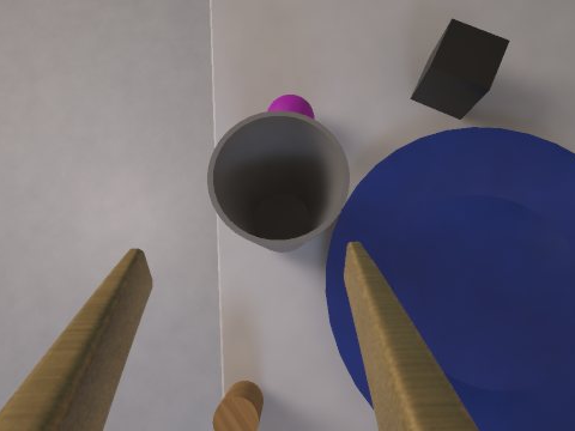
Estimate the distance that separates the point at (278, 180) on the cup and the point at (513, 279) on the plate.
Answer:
I'd say 197mm.
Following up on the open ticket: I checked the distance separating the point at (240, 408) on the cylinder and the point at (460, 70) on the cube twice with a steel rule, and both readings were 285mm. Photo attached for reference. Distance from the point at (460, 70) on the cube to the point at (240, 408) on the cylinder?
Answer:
285mm, going by the figure you gave.
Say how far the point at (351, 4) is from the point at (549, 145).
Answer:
I get 214mm.
